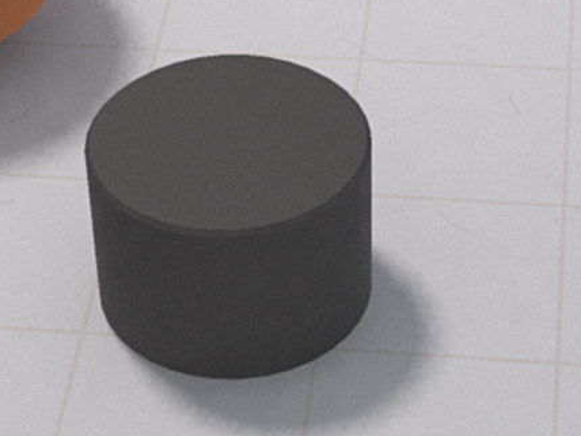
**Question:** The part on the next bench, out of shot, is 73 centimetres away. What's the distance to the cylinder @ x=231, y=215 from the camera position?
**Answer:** approx. 35.2 centimetres

